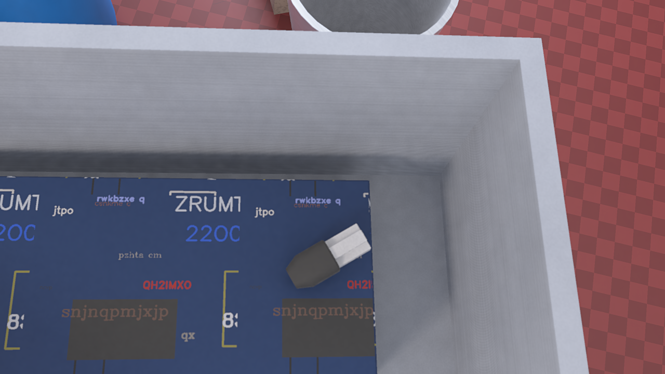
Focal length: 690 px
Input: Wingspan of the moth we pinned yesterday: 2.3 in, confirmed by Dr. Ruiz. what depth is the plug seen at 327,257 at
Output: About 10.7 in.
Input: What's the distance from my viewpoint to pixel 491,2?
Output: About 15.3 in.
